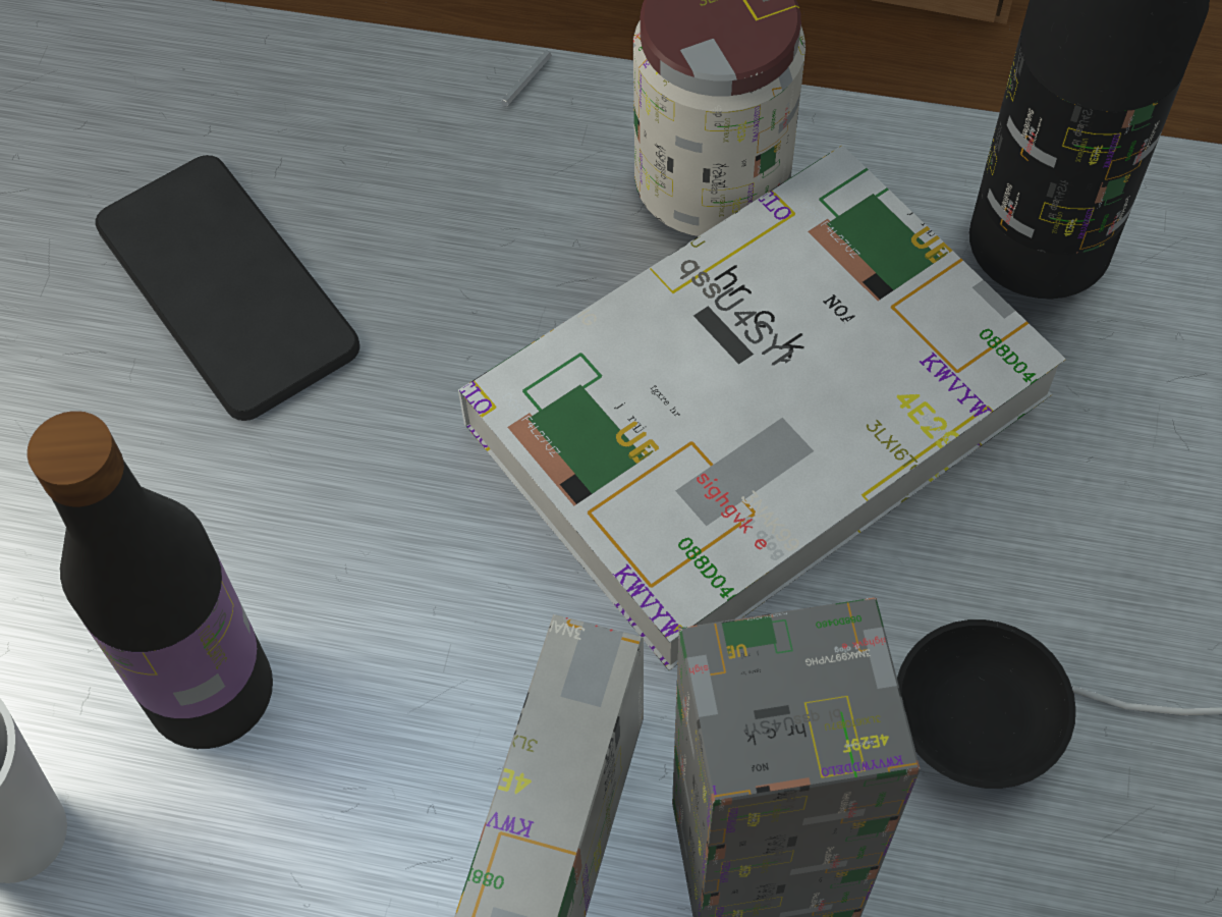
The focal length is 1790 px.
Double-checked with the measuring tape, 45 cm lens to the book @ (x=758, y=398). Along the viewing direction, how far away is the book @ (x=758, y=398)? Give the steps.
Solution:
Distance ≈ 45.0 cm, as given
So the depth is 45.0 cm.
